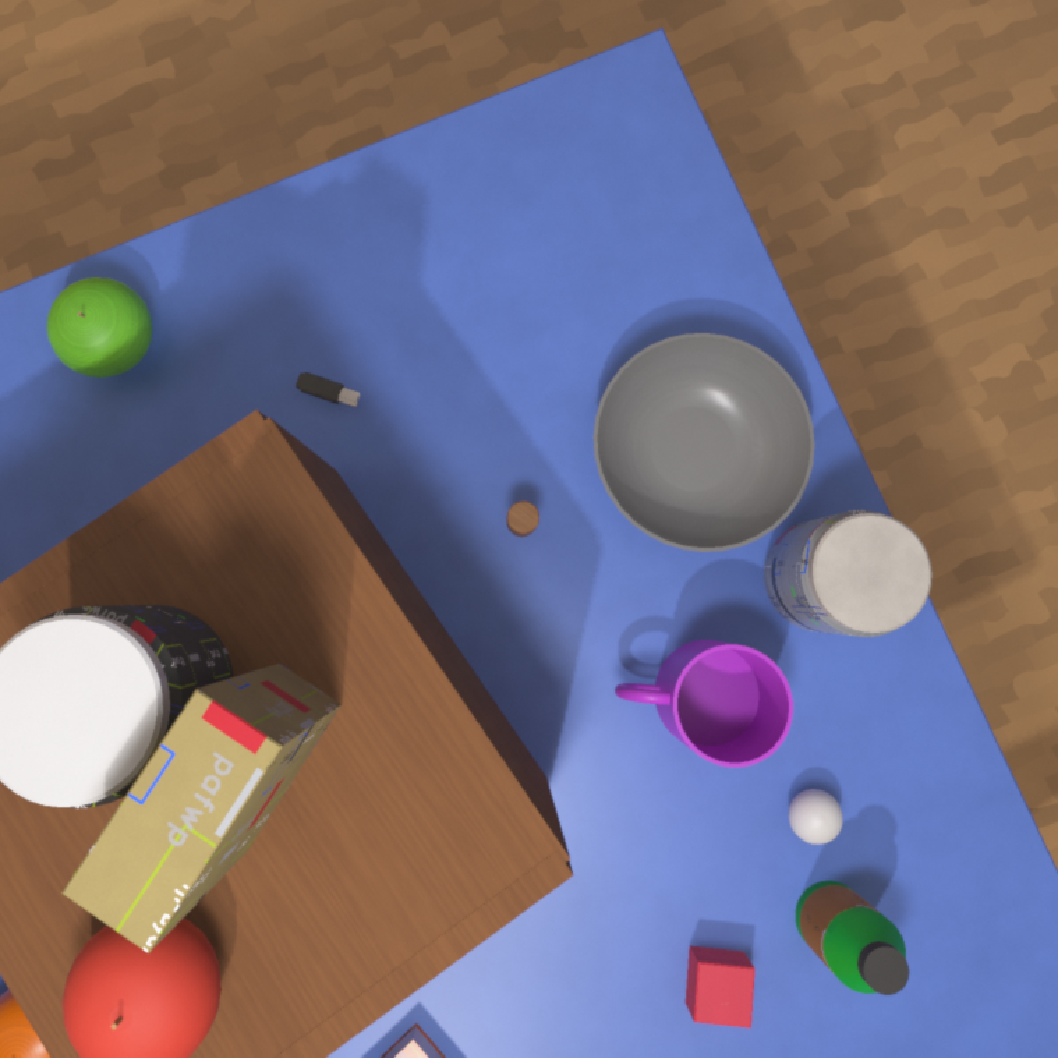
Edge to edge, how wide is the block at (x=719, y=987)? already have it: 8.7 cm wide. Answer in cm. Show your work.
Physical size ≈ 8.7 cm (as stated)
No estimate is needed, so the answer is 8.7 cm.
